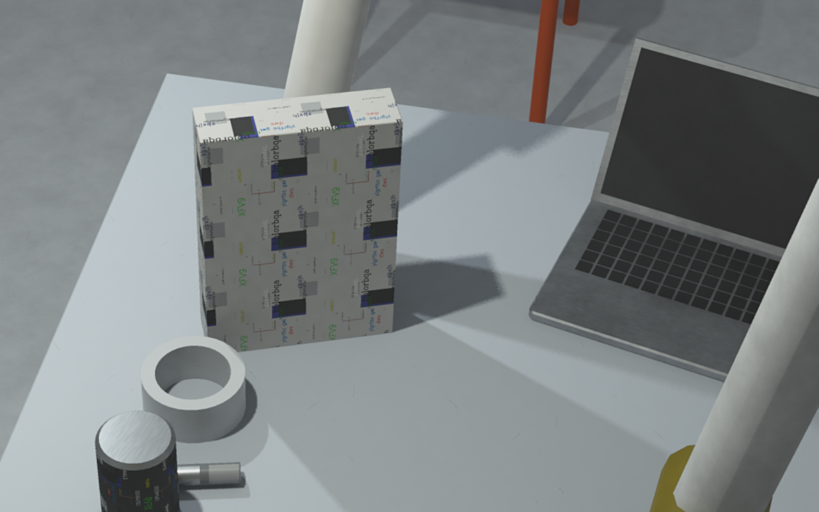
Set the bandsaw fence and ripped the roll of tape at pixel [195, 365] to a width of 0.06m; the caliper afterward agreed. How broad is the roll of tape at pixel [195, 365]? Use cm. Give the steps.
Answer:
Physical span = 6.0 cm, as given
No estimate is needed, so the answer is 6.0 cm.
